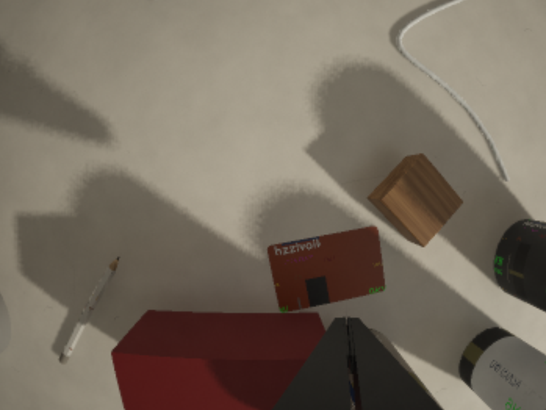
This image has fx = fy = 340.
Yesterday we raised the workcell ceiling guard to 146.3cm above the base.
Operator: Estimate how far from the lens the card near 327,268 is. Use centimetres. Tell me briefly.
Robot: 25.4cm, roughly.
